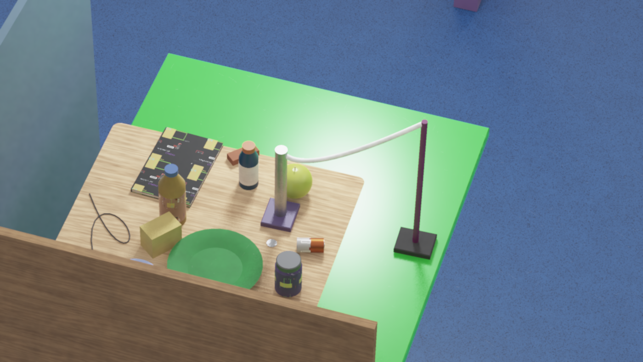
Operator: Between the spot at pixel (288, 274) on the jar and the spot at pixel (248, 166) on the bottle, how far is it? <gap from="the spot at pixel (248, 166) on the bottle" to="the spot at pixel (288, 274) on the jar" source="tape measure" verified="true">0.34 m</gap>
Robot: 0.34 m
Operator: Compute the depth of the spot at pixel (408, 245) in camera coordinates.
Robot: 5.29 m
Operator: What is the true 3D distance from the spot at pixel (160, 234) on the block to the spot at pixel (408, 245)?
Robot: 0.56 m
